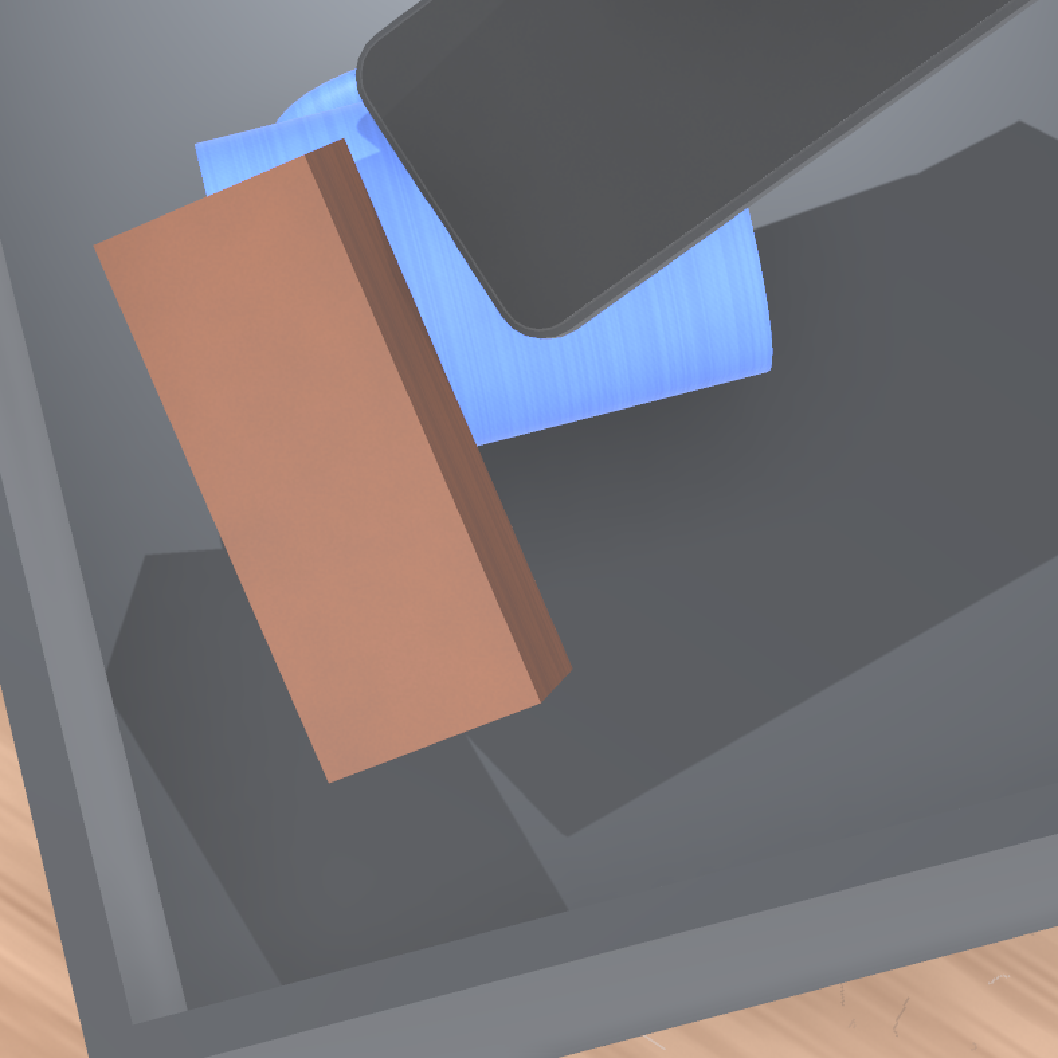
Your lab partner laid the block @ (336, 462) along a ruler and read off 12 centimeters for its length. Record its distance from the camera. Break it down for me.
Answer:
True span = 12.0 cm (as stated)
Edges: (219, 192), (452, 735)
Span in the image = sqrt((452 - 219)^2 + (735 - 192)^2) = 591 px
Focal length: about 4170 px
Depth = focal length * true span / span in the image = 4170 * 12.0 / 591 = 84.7 cm
